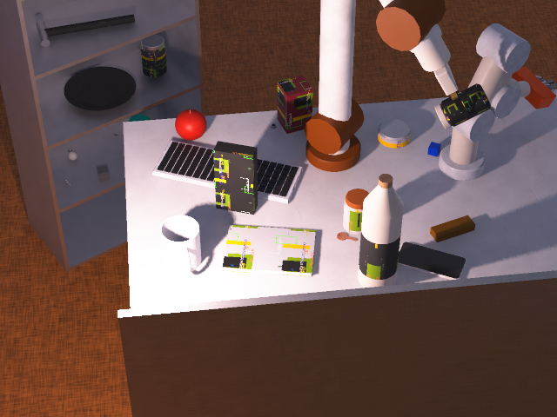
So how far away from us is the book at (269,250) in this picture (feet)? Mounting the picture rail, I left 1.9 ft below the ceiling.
8.9
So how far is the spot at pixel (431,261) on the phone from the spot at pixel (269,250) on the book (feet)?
1.2
